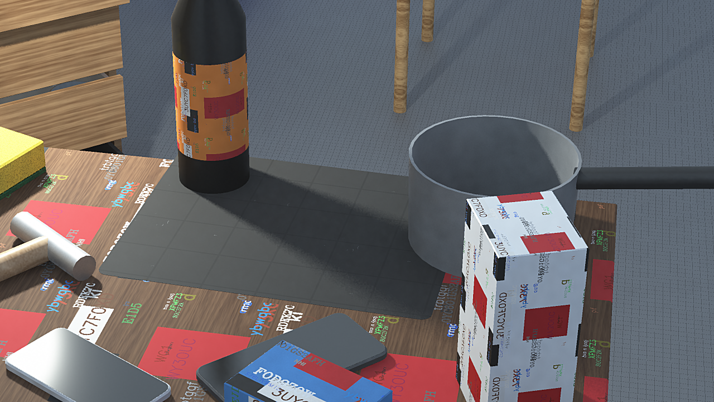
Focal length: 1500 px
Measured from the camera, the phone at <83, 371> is 130.7 cm away.
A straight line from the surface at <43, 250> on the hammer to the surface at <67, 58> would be 124.4 cm long.
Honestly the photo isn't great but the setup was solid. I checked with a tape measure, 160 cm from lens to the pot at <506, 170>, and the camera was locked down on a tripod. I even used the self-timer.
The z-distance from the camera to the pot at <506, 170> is 160 cm.
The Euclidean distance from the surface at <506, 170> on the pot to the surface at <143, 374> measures 48 cm.
